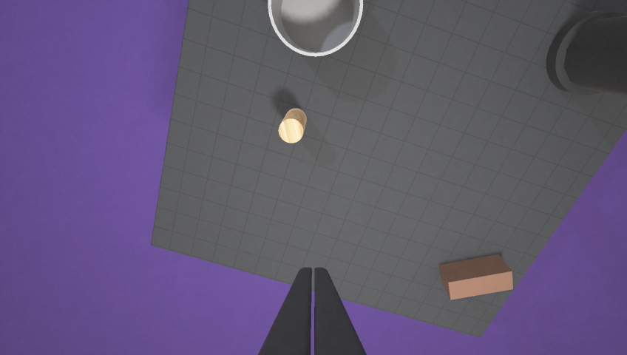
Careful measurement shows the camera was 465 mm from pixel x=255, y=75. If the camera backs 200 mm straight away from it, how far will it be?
665 mm.
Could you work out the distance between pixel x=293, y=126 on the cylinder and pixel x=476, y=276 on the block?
383 mm.
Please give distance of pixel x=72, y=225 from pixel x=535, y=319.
2382 mm.
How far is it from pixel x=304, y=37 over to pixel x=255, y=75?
87 mm.
